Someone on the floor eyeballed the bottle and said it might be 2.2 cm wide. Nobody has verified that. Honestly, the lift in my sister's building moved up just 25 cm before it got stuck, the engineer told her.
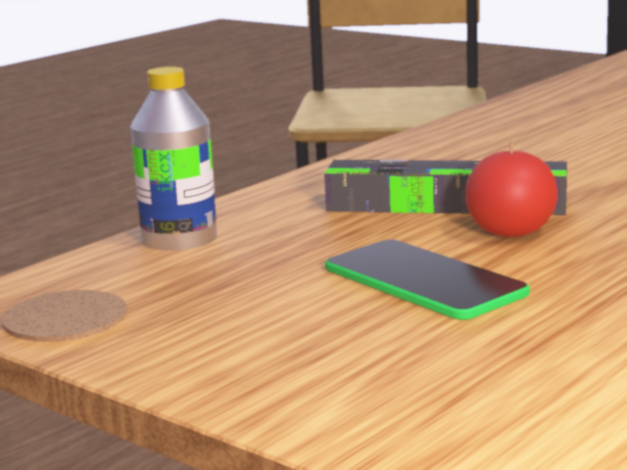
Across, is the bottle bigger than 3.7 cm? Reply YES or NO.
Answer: YES
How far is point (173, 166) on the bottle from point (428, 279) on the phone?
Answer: 24.1 cm
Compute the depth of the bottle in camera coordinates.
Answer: 105.5 cm
